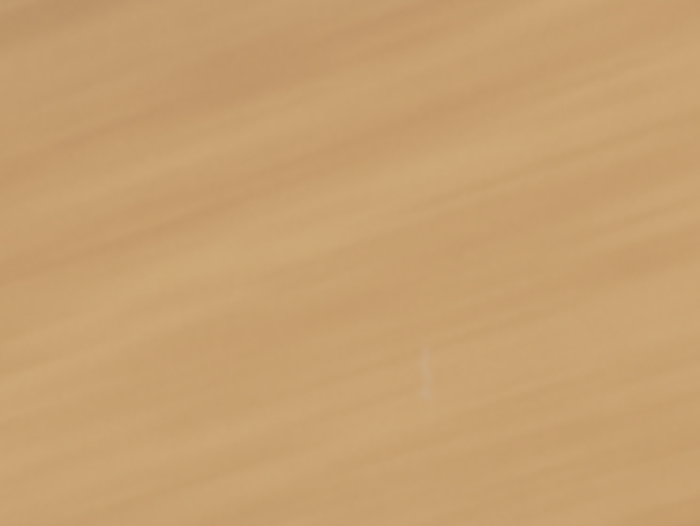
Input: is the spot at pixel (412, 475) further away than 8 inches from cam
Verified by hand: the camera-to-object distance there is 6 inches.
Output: no
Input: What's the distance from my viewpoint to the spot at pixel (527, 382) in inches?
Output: 6 inches
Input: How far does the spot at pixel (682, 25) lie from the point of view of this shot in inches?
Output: 5 inches
